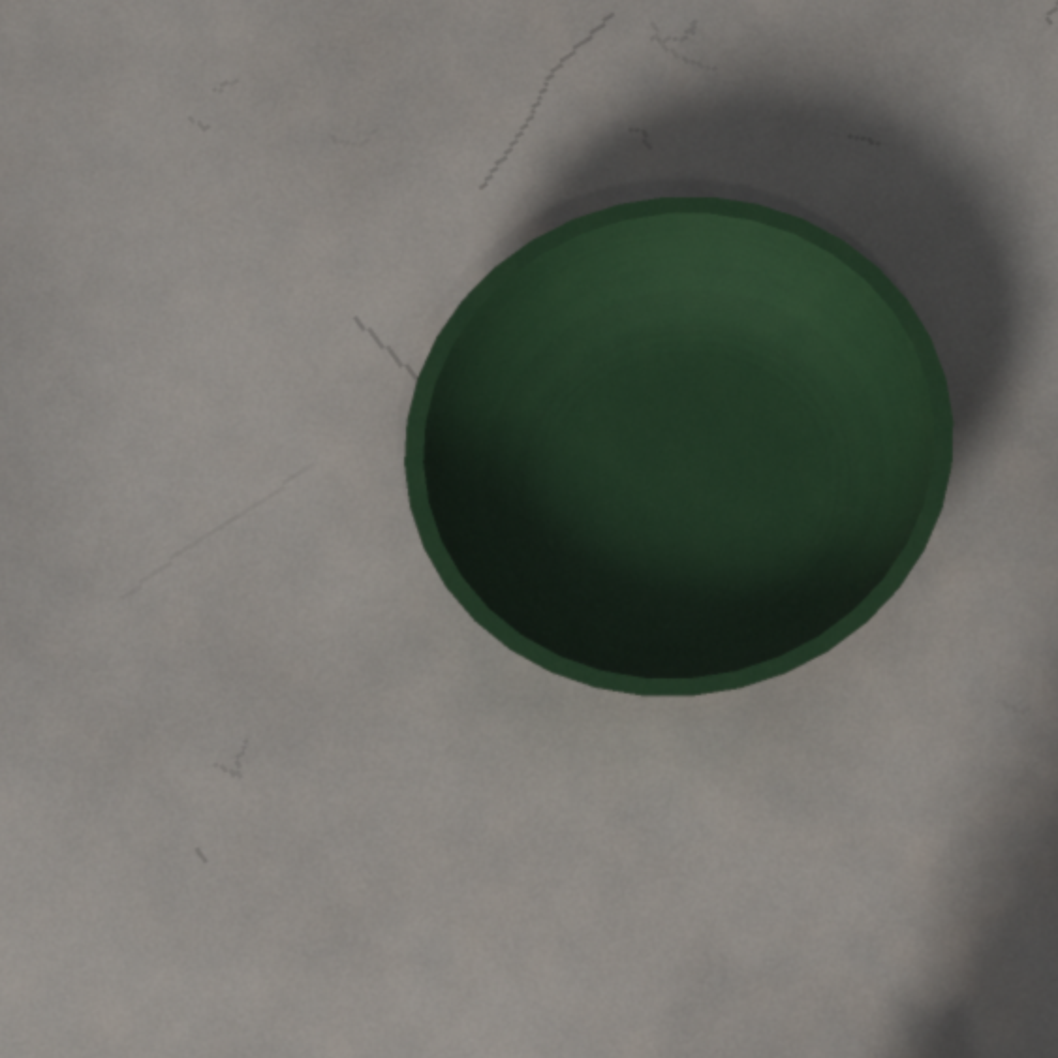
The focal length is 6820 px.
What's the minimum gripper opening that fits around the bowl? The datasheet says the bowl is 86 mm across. 86 mm
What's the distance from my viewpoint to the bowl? 1089 mm
